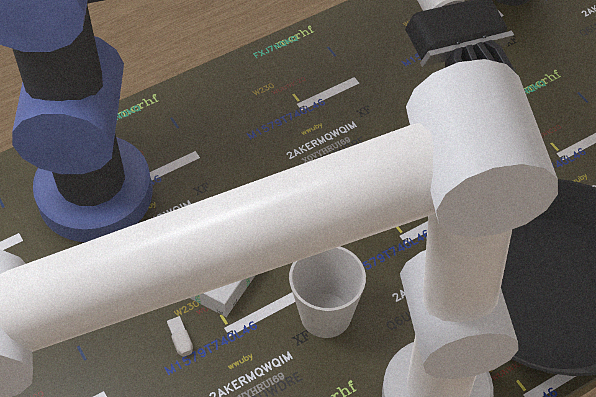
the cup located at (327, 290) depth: 1135 millimetres
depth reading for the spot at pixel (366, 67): 1329 millimetres
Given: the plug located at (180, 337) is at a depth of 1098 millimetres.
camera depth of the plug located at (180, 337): 1098 millimetres
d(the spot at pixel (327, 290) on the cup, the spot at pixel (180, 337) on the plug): 165 millimetres
